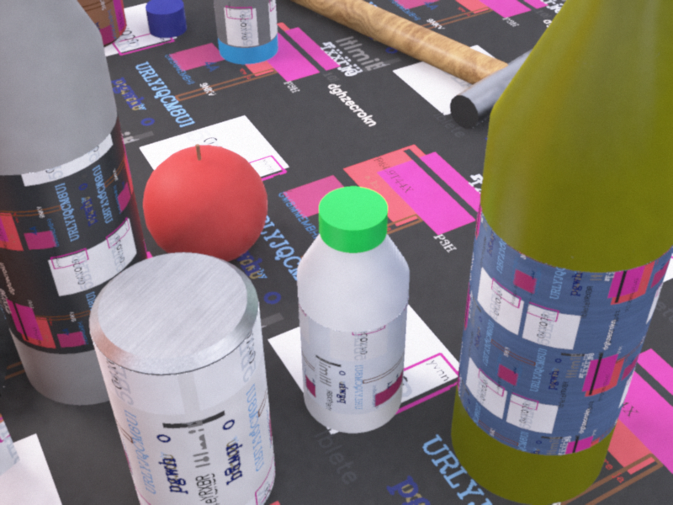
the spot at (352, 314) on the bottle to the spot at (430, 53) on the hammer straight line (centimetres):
36.5
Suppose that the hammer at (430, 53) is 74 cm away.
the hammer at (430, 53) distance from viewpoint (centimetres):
74
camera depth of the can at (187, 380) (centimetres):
34.7
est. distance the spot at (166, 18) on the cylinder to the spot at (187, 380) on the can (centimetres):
52
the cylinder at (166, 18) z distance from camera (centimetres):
78.8
